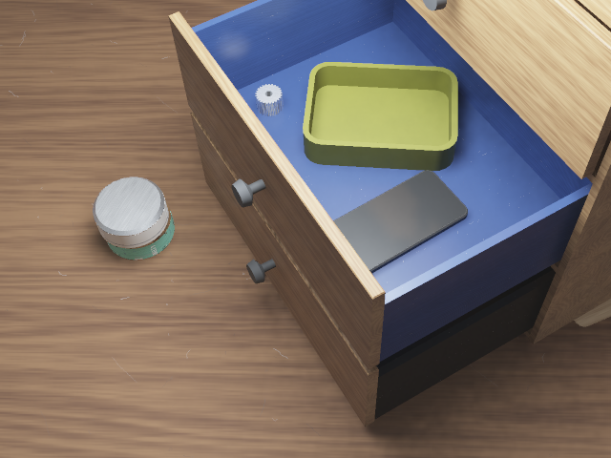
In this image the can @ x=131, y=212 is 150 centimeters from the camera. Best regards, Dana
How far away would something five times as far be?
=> 750 centimeters
